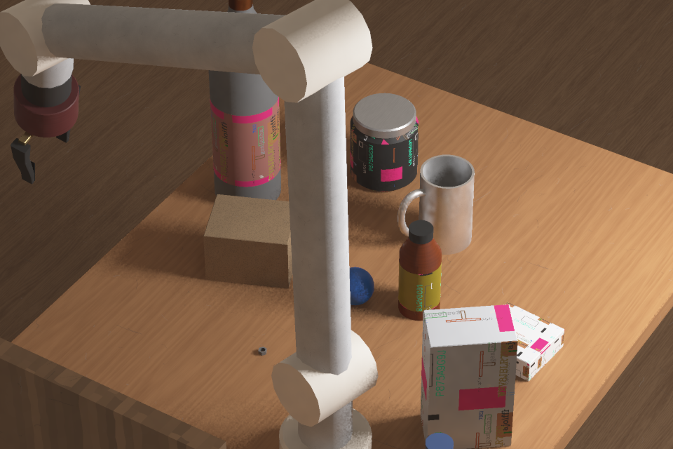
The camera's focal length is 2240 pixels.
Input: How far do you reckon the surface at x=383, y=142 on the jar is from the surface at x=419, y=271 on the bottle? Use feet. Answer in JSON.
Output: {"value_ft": 0.8}
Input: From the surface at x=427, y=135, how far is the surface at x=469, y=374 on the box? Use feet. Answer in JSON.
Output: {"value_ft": 2}
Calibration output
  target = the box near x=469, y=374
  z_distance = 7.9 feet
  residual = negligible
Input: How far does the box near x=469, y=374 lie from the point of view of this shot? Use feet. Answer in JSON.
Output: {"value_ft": 7.9}
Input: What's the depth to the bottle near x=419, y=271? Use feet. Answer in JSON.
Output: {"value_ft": 8.5}
